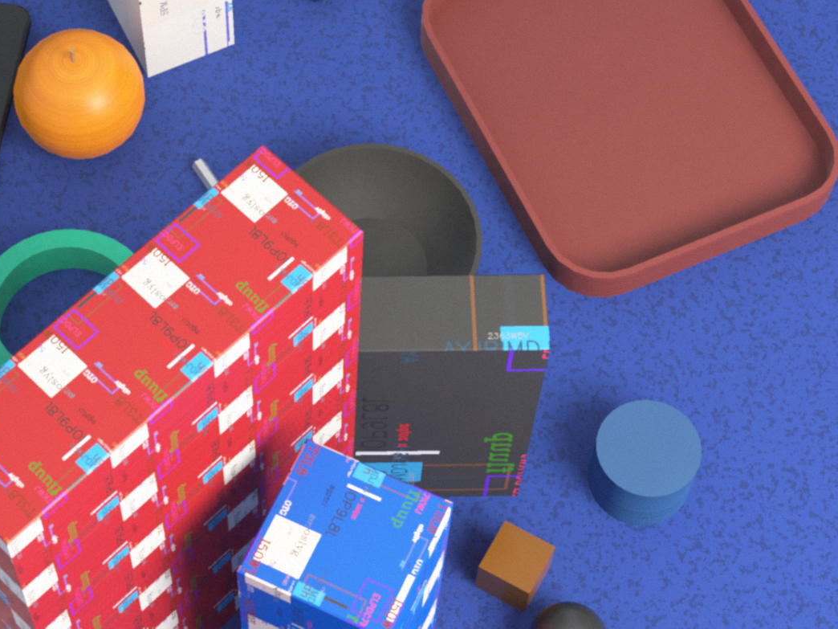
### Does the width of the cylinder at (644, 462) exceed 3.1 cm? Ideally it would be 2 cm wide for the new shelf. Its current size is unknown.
Yes.

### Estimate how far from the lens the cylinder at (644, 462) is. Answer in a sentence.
The cylinder at (644, 462) sits 110.4 cm from the camera.

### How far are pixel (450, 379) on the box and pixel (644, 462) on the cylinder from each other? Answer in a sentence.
The Euclidean distance from pixel (450, 379) on the box to pixel (644, 462) on the cylinder measures 14.7 cm.

